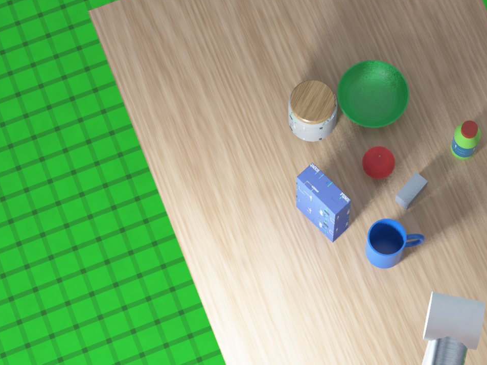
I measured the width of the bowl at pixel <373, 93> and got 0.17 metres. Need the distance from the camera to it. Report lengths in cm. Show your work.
True span ≈ 17.0 cm (from the question)
Edges: (337, 93), (409, 93)
Apparent span = 409 − 337 = 72 px
Focal length ≈ 1590 px
Distance from the camera = focal length × true span ÷ apparent span = 1590 × 17.0 ÷ 72 = 375.4 cm
